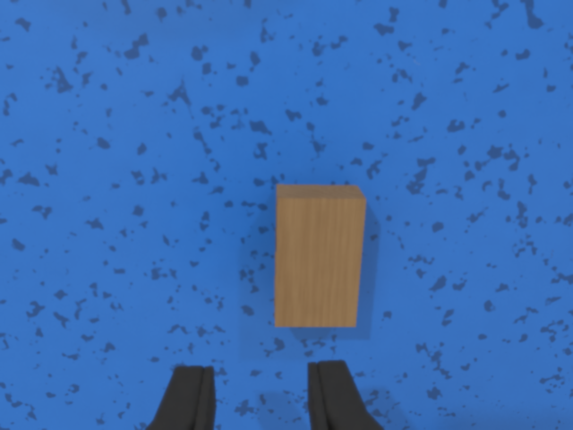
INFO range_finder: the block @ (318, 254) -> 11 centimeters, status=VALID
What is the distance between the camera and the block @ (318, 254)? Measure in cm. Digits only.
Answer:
11
